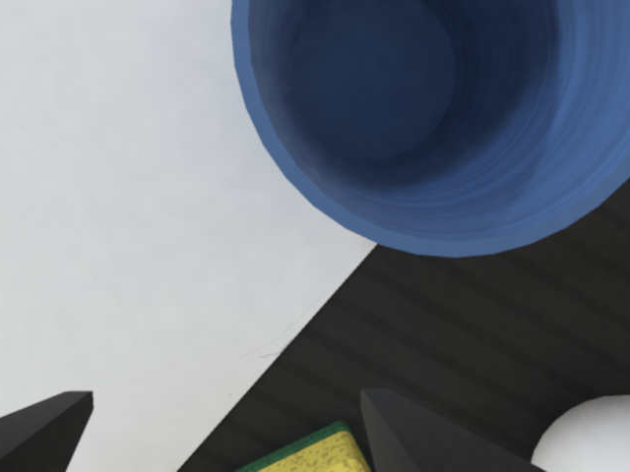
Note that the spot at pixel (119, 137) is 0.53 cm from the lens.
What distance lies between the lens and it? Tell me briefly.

0.53 cm can't be right. It looks like about 17.7 cm.

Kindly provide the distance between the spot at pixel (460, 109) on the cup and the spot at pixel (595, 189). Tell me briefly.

Close to 7.3 cm.

